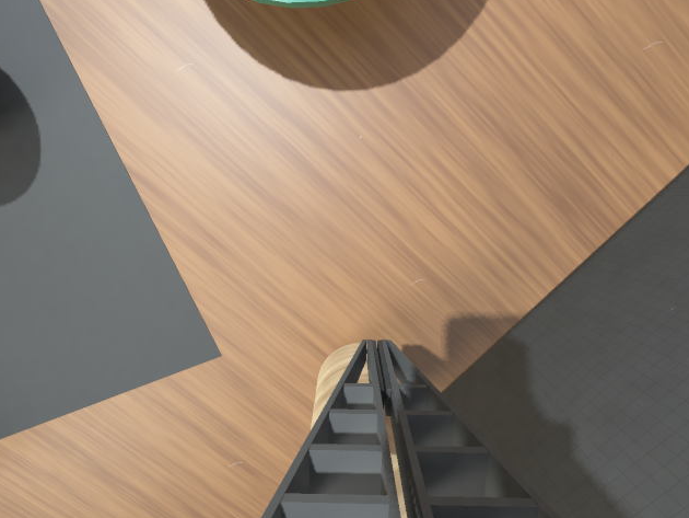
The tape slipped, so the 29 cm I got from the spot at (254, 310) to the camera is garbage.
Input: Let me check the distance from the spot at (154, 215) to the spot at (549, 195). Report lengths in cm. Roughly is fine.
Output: 20 cm
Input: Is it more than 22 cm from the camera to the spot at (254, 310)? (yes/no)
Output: no
